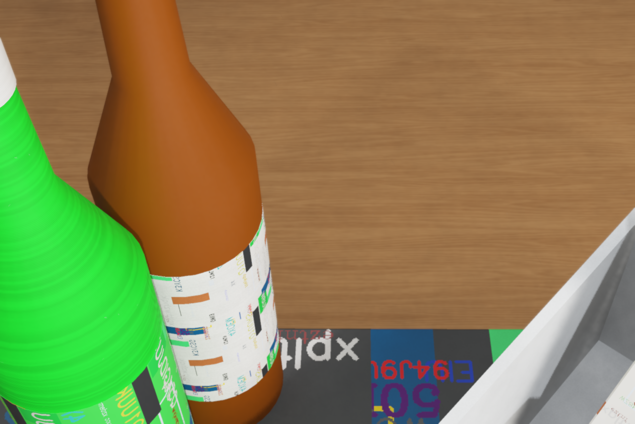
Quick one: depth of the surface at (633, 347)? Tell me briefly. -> Roughly 50.9 cm from the viewpoint.
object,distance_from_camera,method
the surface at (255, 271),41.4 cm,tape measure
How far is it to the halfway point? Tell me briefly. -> Going by the figure you gave, it's 20.7 cm.
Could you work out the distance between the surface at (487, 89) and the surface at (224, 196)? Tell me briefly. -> 143.4 cm
